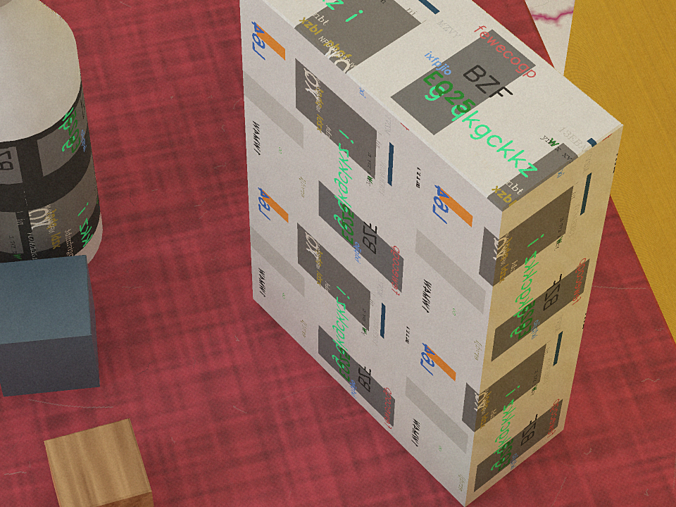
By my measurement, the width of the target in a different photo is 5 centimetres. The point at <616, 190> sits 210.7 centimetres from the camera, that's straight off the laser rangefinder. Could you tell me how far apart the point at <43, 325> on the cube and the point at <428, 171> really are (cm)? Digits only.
29.1
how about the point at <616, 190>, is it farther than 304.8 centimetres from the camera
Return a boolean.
False
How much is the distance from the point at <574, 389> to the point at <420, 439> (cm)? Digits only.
10.7
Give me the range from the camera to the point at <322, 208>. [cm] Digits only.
103.5
